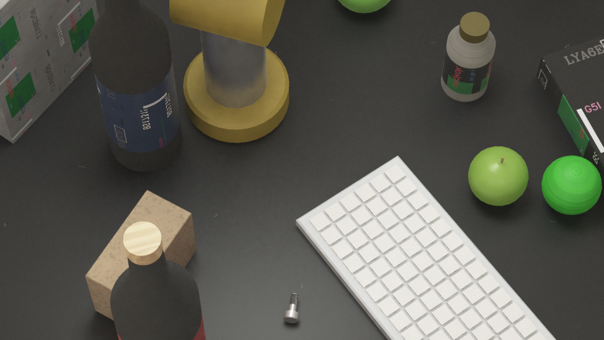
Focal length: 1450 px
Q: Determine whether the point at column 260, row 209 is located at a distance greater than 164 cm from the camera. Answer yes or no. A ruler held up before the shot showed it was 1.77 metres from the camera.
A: Yes
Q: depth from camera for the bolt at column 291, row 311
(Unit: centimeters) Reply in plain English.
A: The z-distance from the camera to the bolt at column 291, row 311 is 168 cm.
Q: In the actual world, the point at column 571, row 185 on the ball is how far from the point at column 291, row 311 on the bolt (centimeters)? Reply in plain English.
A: The straight-line distance between the point at column 571, row 185 on the ball and the point at column 291, row 311 on the bolt is 36 cm.
